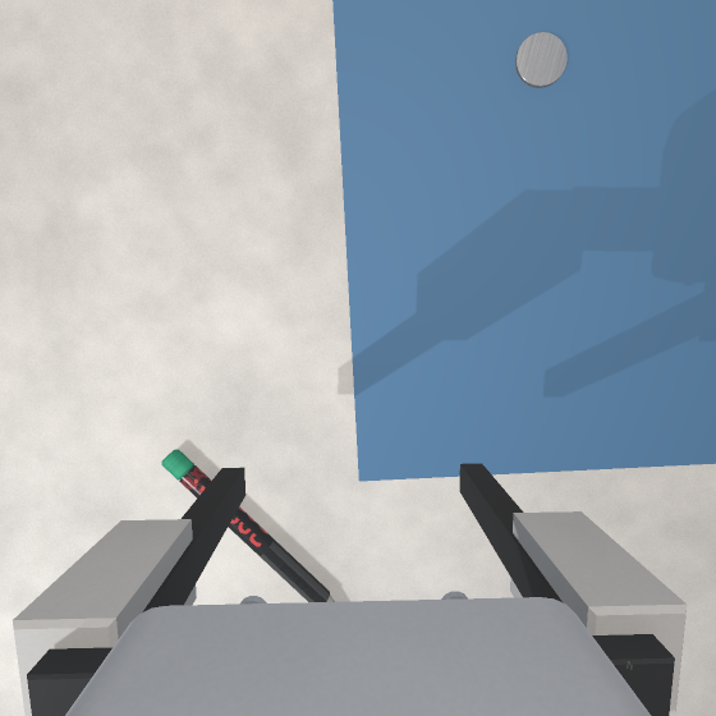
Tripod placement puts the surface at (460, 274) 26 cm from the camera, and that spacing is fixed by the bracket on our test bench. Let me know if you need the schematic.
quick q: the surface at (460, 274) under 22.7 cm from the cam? No
